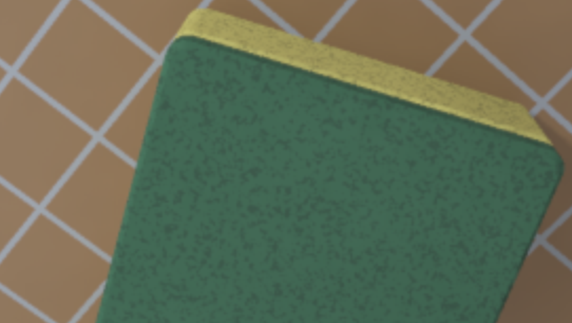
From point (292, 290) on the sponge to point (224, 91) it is 35 mm.
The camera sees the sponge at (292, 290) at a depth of 153 mm.
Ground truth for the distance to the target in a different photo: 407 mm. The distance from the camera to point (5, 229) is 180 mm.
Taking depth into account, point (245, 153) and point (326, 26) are 34 mm apart.
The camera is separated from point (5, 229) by 180 mm.
